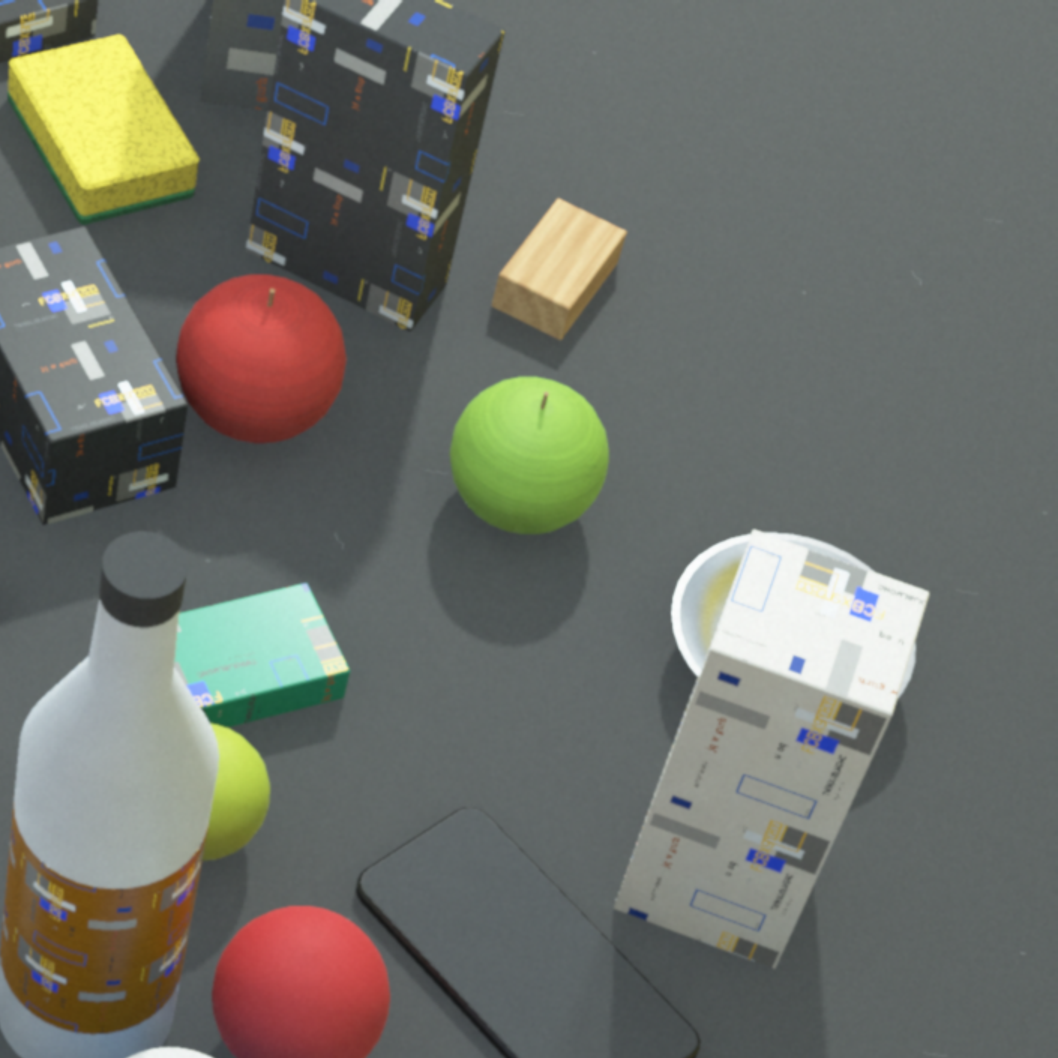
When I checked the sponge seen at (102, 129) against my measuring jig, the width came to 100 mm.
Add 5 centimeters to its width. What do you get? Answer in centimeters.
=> 15 centimeters.
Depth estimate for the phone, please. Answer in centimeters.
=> About 190 centimeters.
